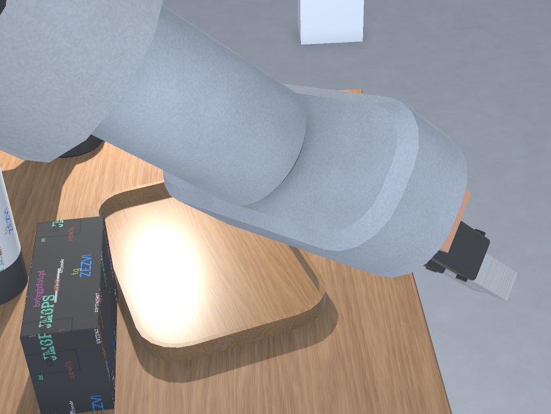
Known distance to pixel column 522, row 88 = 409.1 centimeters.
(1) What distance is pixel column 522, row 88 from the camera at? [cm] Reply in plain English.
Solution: It's 409.1 centimeters.
